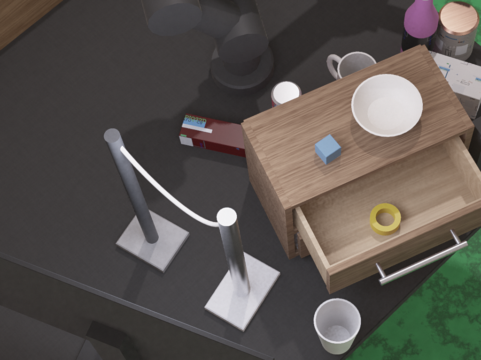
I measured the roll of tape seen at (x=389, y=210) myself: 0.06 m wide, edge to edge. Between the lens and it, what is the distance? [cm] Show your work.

True size ≈ 6.0 cm (your figure)
Edge pixels: (369, 219), (400, 219)
Apparent size = 400 − 369 = 31 px
Focal length ≈ 1100 px
Distance from the camera = focal length × true size / apparent size = 1100 × 6.0 / 31 = 212.9 cm
